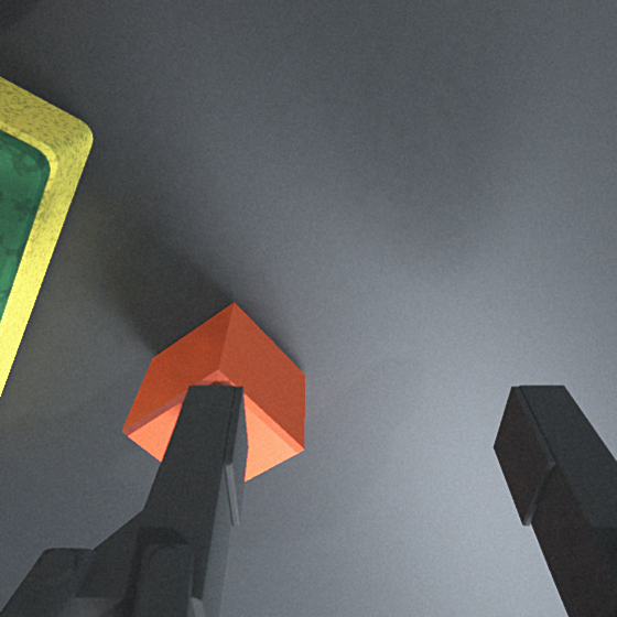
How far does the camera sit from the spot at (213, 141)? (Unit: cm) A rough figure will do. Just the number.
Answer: 11
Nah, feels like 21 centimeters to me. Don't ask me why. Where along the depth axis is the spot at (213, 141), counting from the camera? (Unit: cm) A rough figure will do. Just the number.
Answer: 11
